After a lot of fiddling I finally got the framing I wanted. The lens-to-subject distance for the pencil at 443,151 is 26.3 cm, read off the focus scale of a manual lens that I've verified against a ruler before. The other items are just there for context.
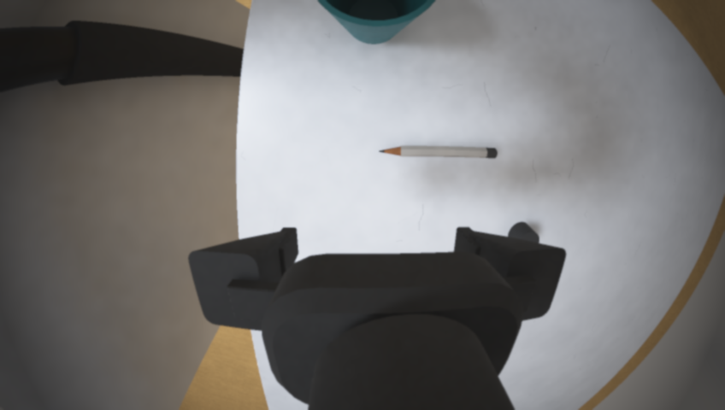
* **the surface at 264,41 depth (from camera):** 23.1 cm
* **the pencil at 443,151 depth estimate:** 26.3 cm
